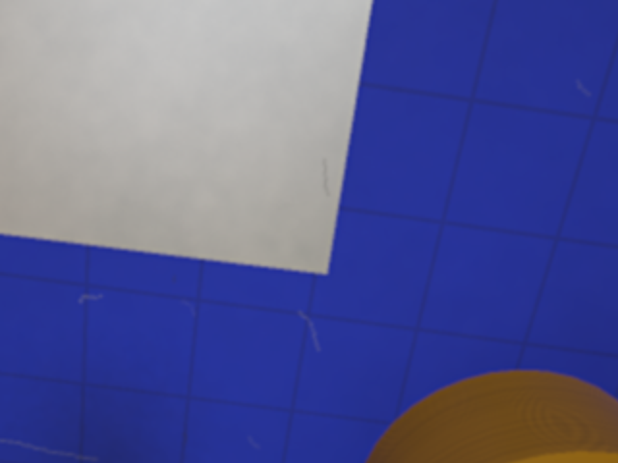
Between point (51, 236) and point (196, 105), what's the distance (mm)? 60 mm
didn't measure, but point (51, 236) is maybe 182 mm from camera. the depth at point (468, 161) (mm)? 198 mm
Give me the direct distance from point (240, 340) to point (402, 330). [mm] 53 mm
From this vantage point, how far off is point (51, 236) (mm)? 199 mm
